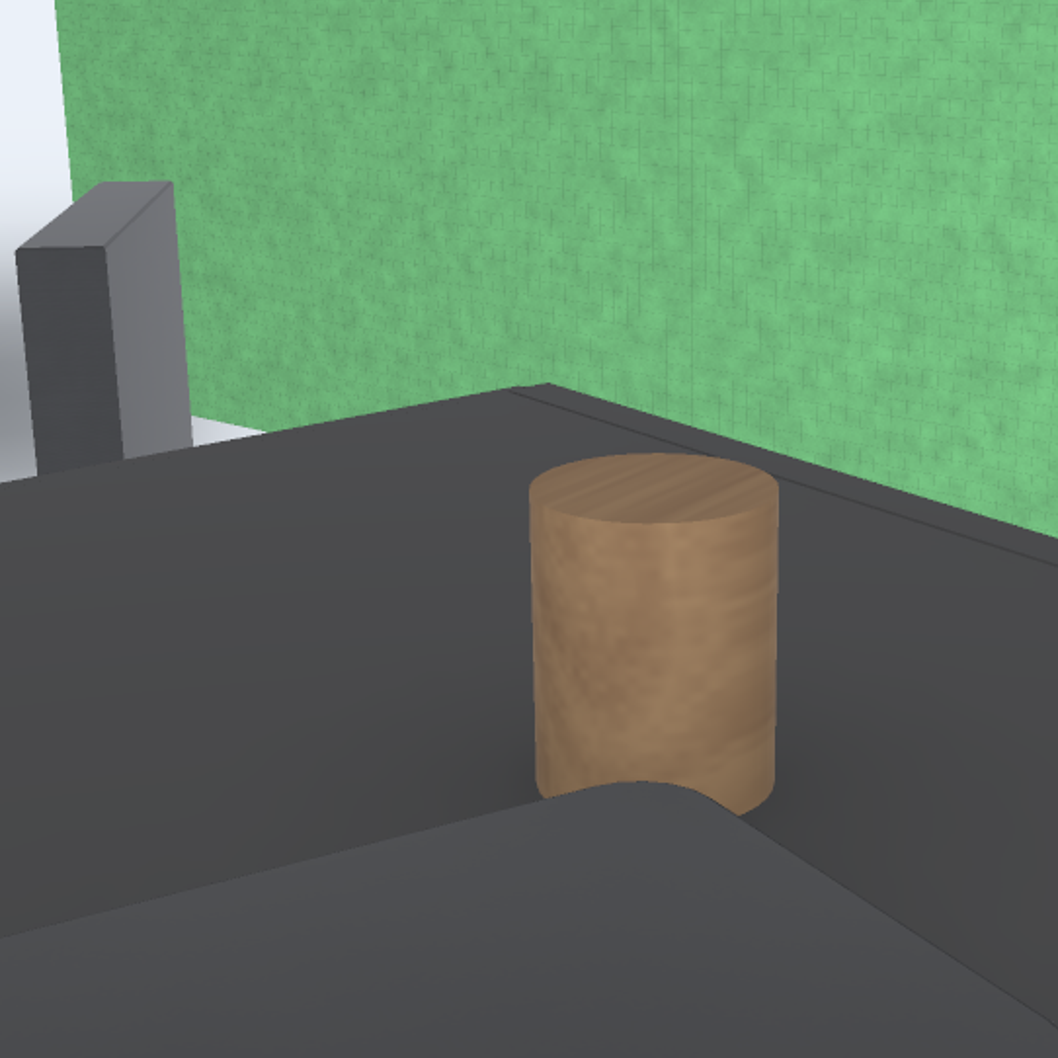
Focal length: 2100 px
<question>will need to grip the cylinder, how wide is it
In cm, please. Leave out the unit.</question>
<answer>2.8</answer>
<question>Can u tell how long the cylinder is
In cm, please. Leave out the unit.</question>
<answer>3.9</answer>
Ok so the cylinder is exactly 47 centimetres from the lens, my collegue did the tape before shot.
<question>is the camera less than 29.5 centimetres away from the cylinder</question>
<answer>No.</answer>
